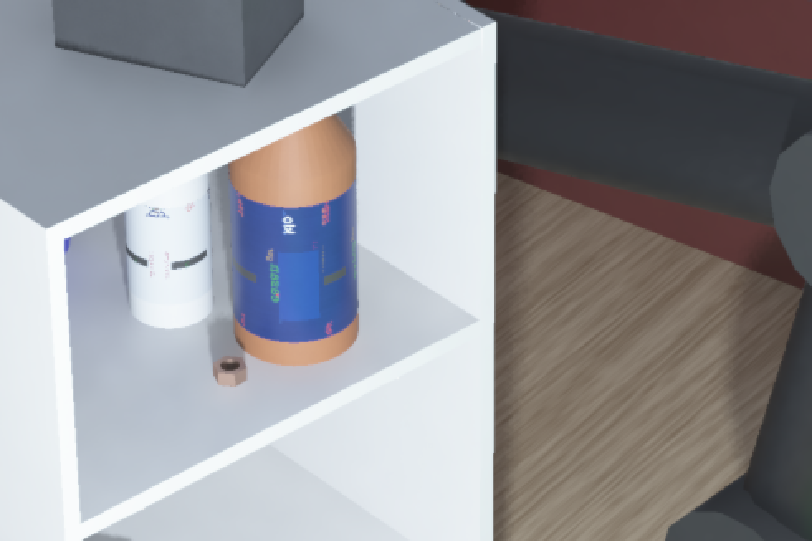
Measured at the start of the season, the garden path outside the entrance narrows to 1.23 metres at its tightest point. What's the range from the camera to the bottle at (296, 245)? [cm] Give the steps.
True size ≈ 6.5 cm
Edges: (232, 242), (356, 237)
Apparent size = √((356 − 232)² + (242 − 237)²) = 124 px
Focal length ≈ 4520 px
Depth = focal length × true size ÷ apparent size = 4520 × 6.5 ÷ 124 = 236.9 cm
